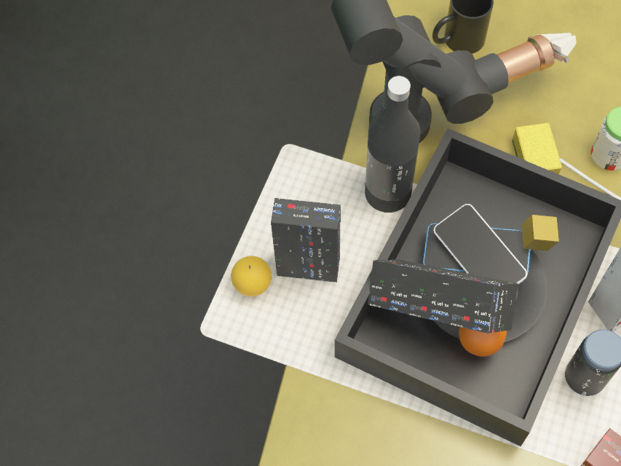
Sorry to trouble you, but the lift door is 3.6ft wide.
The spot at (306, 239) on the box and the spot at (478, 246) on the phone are 0.9ft apart.
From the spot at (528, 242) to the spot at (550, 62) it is 1ft.
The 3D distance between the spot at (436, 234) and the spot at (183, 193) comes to 3.7ft.
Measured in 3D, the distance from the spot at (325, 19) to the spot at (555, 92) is 3.9ft.
